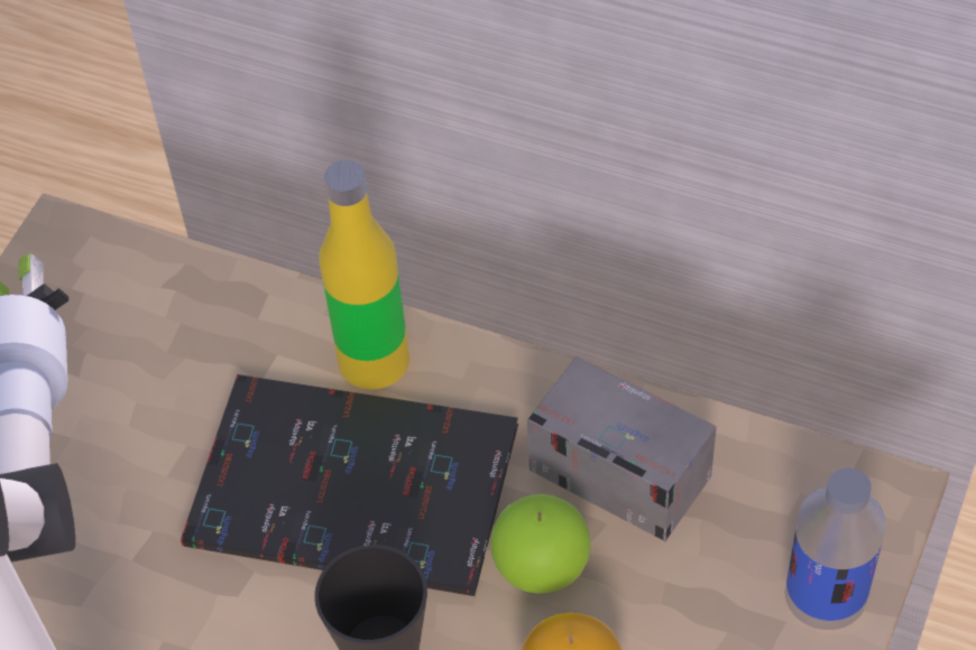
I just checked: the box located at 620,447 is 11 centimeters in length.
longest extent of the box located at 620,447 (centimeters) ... 11
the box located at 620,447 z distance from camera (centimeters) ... 114
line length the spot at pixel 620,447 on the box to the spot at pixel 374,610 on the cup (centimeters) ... 17
